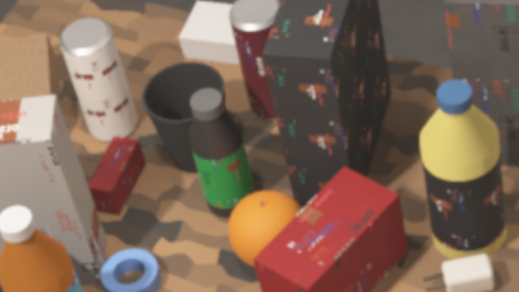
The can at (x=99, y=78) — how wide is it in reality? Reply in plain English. The true width of the can at (x=99, y=78) is 0.05 meters.
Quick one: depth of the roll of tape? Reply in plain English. Relative to the camera, the roll of tape sits at a depth of 1.68 meters.
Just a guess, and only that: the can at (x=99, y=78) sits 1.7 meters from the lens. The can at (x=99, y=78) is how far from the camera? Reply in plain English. Measured from the camera, the can at (x=99, y=78) is 1.73 meters away.
